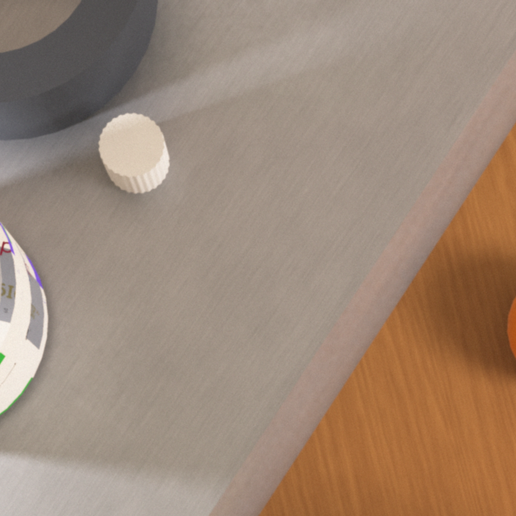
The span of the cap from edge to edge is 2.3 centimetres.
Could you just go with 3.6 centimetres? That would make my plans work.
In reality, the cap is 2.3 centimetres wide.
